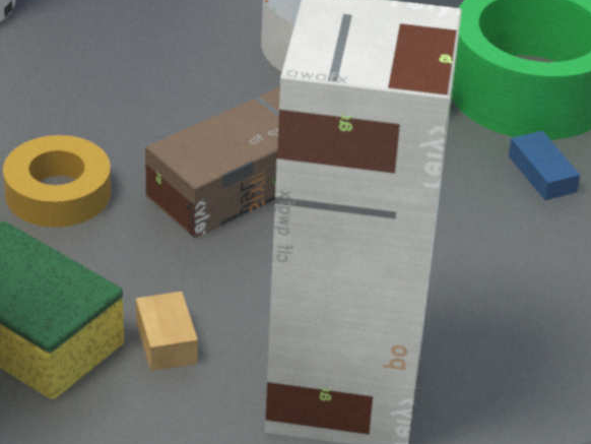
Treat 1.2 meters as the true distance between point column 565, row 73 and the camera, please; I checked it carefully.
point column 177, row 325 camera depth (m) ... 1.05
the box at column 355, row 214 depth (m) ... 0.9
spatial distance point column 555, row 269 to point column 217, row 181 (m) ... 0.22
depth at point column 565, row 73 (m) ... 1.2
